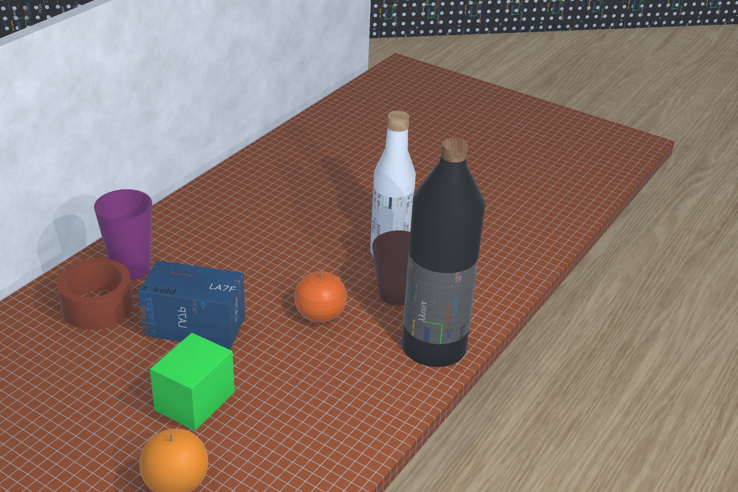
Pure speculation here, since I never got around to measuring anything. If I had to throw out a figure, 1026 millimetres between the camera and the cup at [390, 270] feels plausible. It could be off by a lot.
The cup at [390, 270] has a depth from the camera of 1380 millimetres.
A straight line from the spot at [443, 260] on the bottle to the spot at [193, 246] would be 463 millimetres long.
